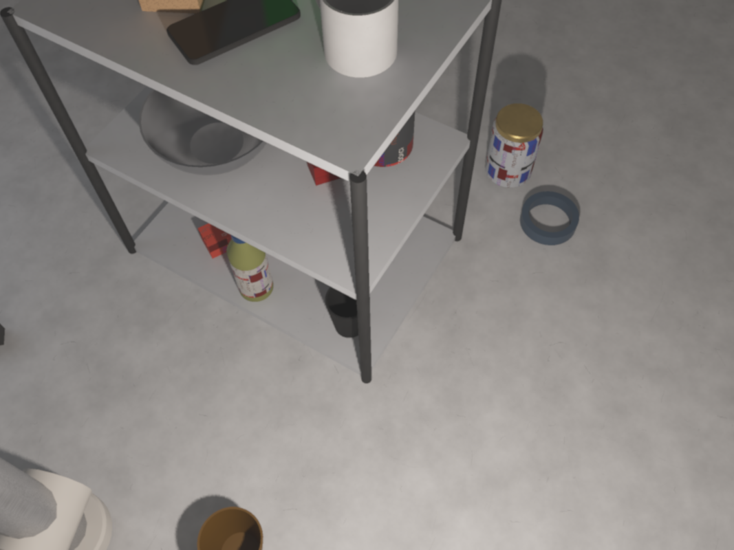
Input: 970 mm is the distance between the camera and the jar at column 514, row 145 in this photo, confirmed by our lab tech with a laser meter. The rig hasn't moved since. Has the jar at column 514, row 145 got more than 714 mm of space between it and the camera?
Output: Yes.
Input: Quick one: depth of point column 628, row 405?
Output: About 886 mm.
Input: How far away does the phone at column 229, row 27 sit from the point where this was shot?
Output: About 644 mm.
